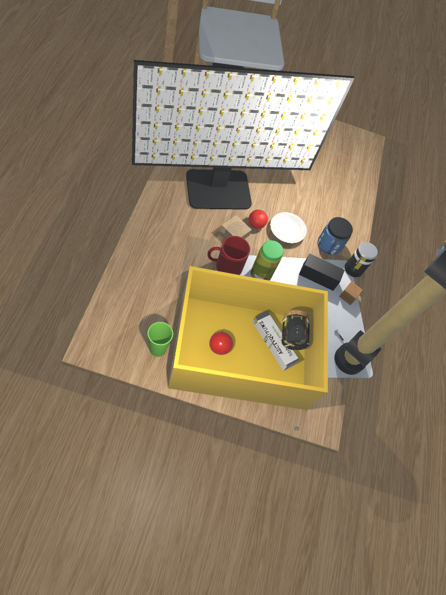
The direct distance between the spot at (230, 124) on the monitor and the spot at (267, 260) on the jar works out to 0.42m.
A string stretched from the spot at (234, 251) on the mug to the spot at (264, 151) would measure 0.33m.
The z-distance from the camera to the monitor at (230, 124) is 1.45m.
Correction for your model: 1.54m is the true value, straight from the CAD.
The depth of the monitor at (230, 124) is 1.54m.
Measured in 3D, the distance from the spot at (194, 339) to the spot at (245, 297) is 0.21m.
